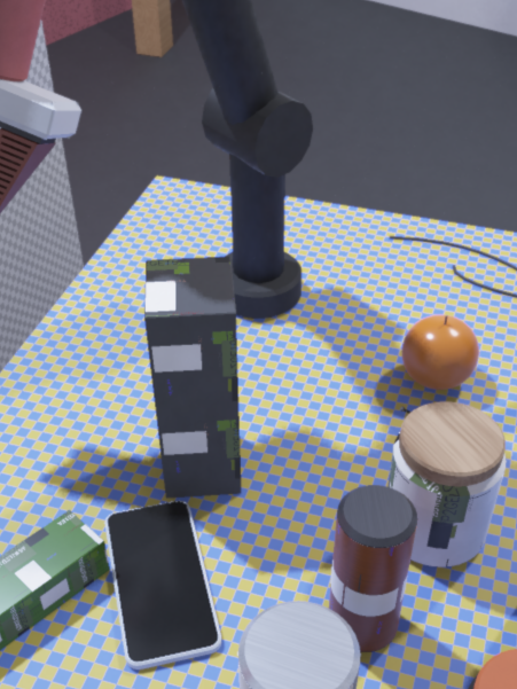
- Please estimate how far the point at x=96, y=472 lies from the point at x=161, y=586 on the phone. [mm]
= 144
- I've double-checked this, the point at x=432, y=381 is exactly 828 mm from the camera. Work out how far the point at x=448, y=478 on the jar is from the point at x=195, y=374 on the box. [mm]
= 203
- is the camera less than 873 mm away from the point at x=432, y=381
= Yep
